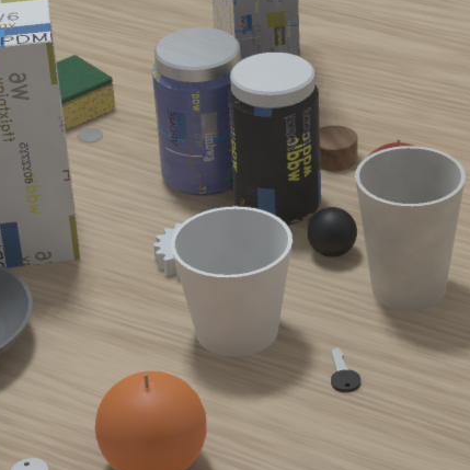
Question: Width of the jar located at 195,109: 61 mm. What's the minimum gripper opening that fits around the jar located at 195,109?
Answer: 61 mm

